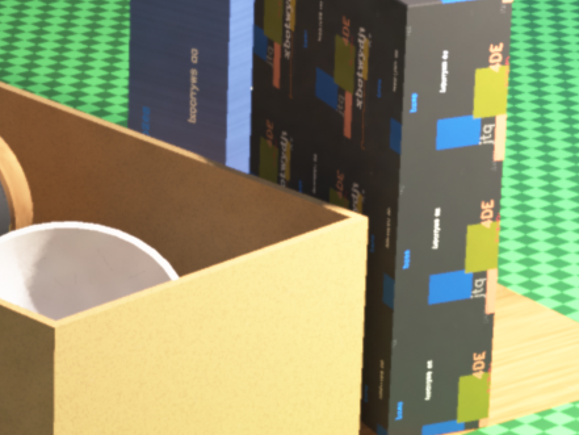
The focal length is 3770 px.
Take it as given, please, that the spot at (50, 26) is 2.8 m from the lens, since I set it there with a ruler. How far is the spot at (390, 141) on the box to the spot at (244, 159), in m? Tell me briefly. 0.4 m
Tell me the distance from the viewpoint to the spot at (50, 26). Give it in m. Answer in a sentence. I'll go with the given 2.8 m.
